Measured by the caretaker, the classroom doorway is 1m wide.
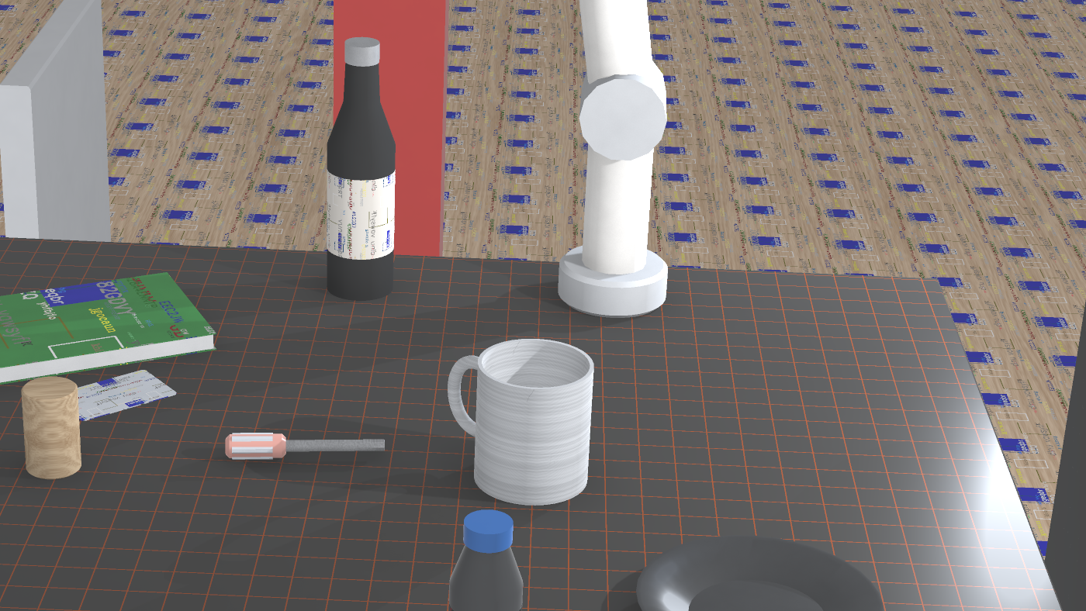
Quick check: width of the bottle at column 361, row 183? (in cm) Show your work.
Distance from the camera ≈ 192.1 cm
Edge pixels: (326, 169), (395, 169)
Size in the image = 395 − 326 = 69 px
Focal length ≈ 2190 px
Actual size = distance from the camera × size in the image / focal length = 192.1 × 69 / 2190 = 6.1 cm
